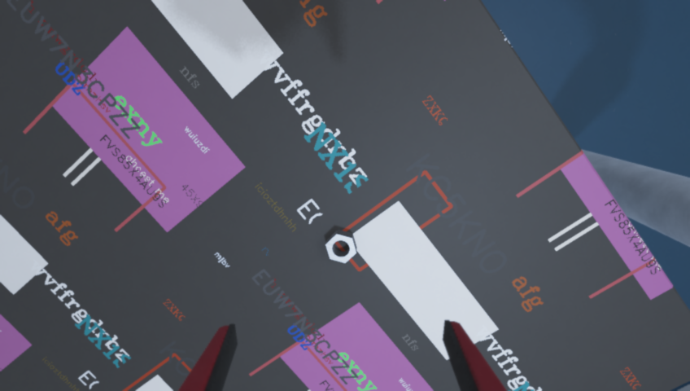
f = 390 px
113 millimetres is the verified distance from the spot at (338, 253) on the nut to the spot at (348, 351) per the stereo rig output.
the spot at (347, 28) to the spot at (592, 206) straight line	267 millimetres
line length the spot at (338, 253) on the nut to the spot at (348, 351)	113 millimetres
